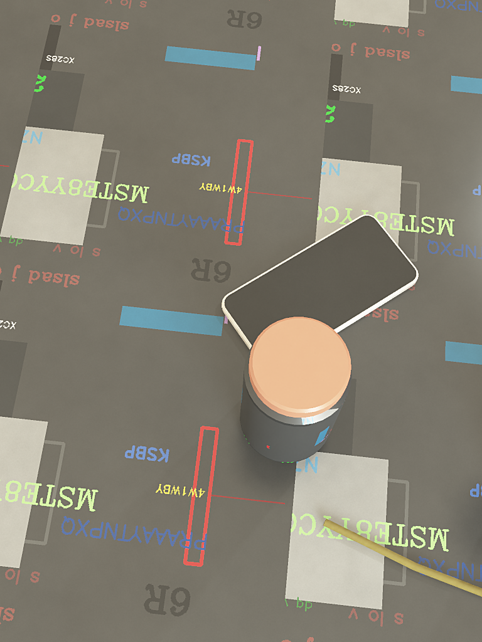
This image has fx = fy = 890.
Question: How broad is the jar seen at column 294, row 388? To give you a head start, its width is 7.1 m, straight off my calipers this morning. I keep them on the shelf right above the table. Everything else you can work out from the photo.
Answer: 7.1 m can't be right. It looks like about 7.1 cm.

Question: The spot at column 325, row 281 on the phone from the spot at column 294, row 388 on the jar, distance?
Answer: Approximately 19.1 cm.

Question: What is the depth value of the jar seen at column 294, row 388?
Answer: Approximately 57.8 cm.

